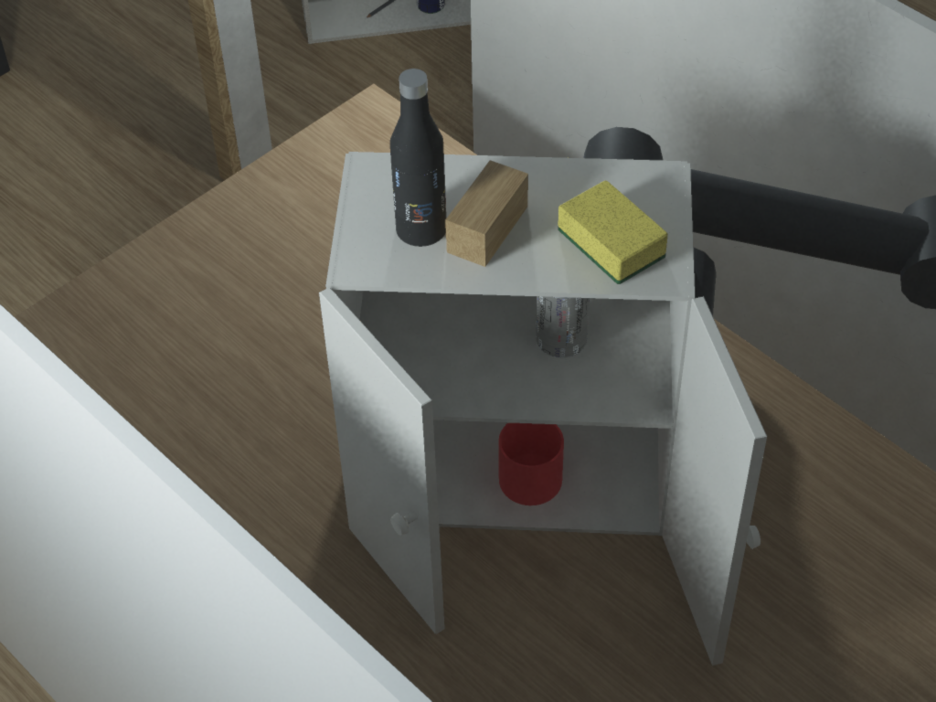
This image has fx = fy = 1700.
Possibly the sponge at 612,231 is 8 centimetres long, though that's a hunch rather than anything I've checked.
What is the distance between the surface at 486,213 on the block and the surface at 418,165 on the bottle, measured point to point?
11 centimetres
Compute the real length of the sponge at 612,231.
12 centimetres
